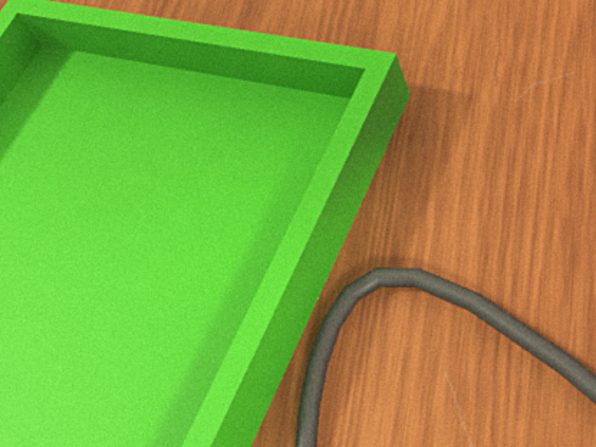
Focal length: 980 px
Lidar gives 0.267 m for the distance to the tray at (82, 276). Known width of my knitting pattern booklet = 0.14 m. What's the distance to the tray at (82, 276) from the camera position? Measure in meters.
0.267 m
